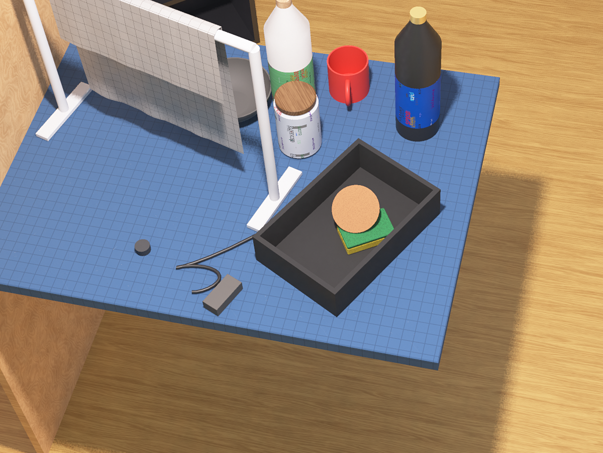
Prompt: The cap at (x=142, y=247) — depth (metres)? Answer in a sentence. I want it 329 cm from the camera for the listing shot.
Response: The camera is separated from the cap at (x=142, y=247) by 2.42 m.

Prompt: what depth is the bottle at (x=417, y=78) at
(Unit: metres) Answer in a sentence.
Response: The distance between the lens and the bottle at (x=417, y=78) is 2.4 m.

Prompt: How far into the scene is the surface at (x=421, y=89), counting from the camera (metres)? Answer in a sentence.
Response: The depth of the surface at (x=421, y=89) is 2.42 m.

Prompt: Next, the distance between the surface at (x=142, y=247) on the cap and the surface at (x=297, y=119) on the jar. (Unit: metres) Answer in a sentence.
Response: A straight line from the surface at (x=142, y=247) on the cap to the surface at (x=297, y=119) on the jar would be 0.38 m long.

